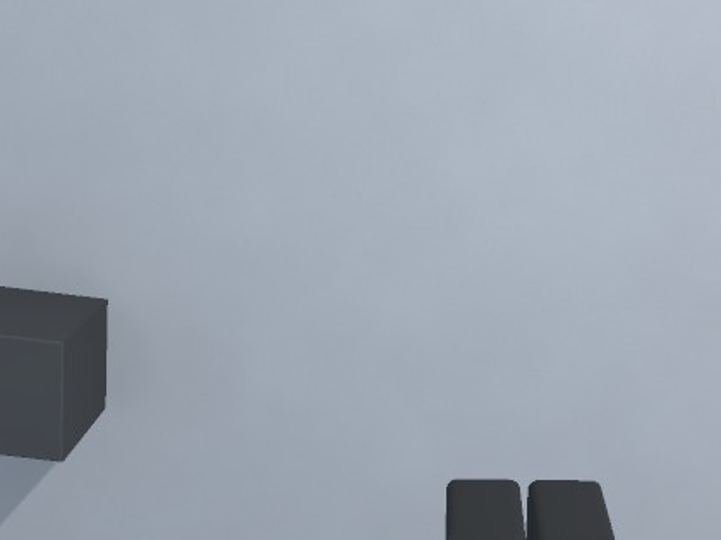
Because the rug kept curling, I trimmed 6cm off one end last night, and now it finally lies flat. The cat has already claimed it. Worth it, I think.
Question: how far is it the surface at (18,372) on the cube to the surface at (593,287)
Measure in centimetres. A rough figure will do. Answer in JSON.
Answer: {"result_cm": 15}

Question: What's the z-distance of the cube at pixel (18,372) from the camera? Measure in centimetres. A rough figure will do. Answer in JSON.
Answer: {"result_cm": 25}

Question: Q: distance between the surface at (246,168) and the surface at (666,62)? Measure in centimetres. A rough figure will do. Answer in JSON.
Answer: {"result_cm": 11}

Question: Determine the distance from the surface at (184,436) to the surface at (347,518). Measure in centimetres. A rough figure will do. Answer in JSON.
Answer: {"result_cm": 5}

